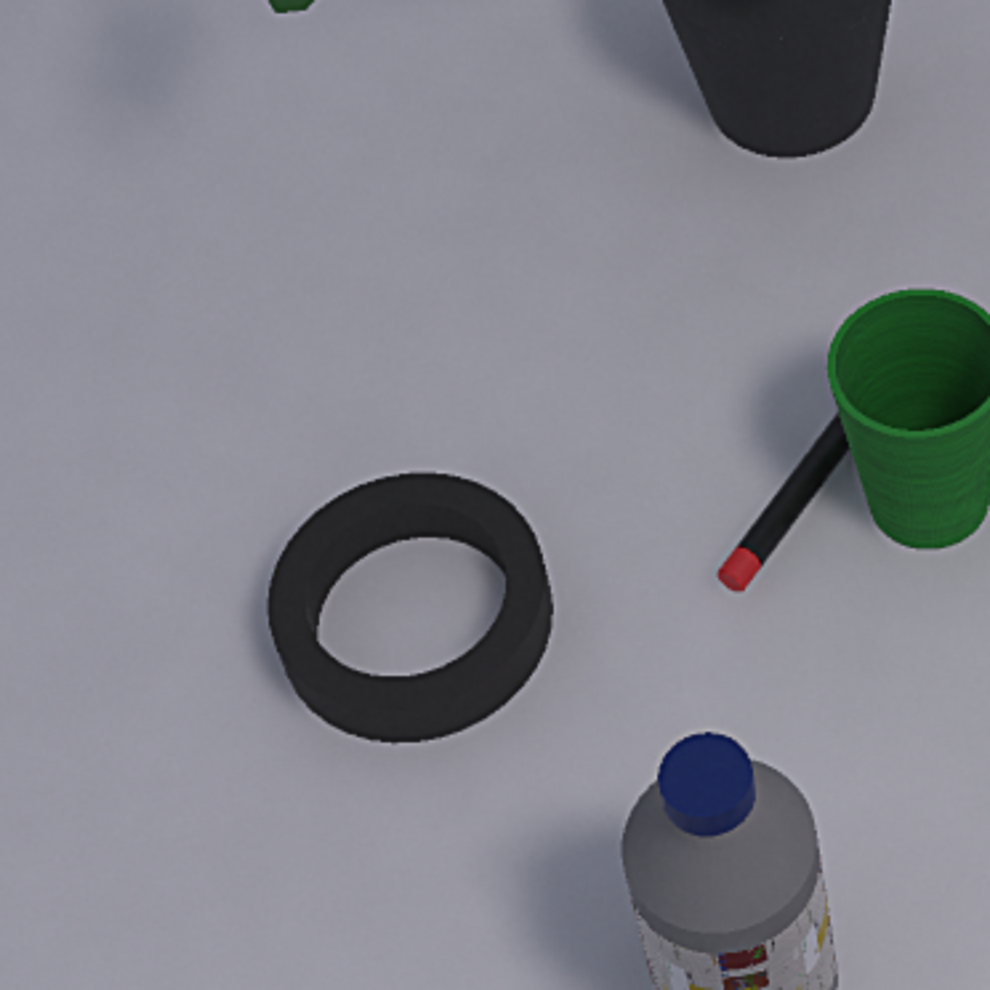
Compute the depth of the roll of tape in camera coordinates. 1.185 m
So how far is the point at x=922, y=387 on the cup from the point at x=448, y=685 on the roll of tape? 0.212 m
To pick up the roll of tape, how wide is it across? 0.103 m
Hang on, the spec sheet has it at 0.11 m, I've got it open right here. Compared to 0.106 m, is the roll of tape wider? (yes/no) yes
